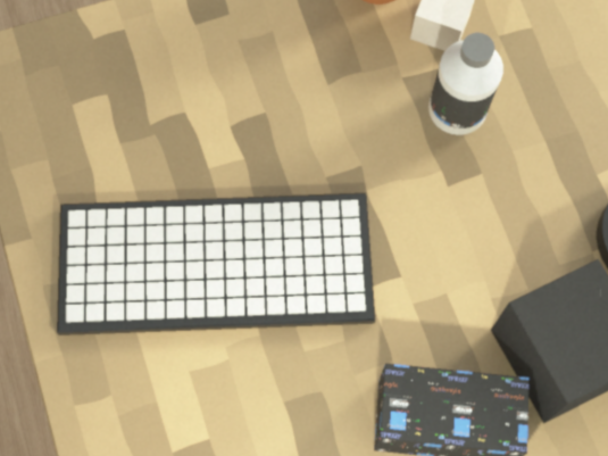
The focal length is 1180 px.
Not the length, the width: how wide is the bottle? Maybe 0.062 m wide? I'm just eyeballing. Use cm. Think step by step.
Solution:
Depth ≈ 110.6 cm
Endpoints: (437, 73), (495, 92)
Apparent span = sqrt((495 - 437)^2 + (92 - 73)^2) = 61 px
Real span = depth * apparent span / focal length = 110.6 * 61 / 1180 = 5.7 cm
